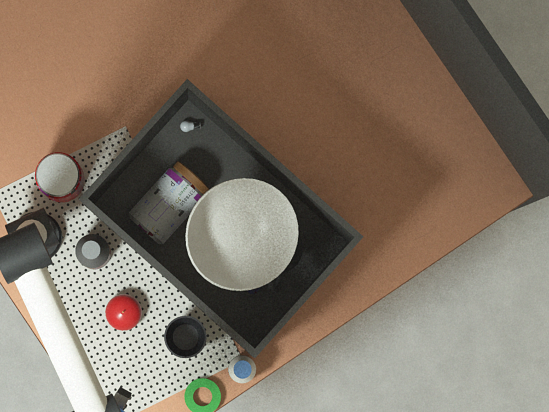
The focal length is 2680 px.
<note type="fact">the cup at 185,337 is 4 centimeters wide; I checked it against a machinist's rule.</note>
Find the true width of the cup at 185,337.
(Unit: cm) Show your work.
Physical size = 4.0 cm (your figure)
So the width is 4.0 cm.
